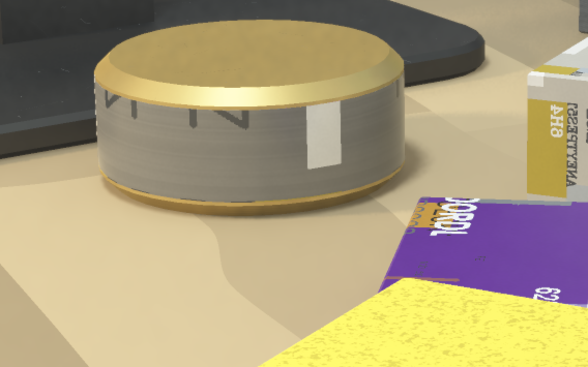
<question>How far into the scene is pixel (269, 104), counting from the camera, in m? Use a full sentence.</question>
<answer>Relative to the camera, pixel (269, 104) sits at a depth of 0.659 meters.</answer>
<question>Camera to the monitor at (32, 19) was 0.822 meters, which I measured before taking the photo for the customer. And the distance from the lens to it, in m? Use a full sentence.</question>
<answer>Along the camera's viewing axis, the monitor at (32, 19) is 0.822 meters out.</answer>
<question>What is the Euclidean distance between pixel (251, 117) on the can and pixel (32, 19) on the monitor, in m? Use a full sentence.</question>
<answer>The vector from pixel (251, 117) on the can to pixel (32, 19) on the monitor has a length of 0.182 meters.</answer>
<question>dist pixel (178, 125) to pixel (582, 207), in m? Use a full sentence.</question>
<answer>The vector from pixel (178, 125) to pixel (582, 207) has a length of 0.118 meters.</answer>
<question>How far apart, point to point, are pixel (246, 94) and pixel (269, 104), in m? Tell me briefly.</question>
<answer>The straight-line distance between pixel (246, 94) and pixel (269, 104) is 0.007 meters.</answer>
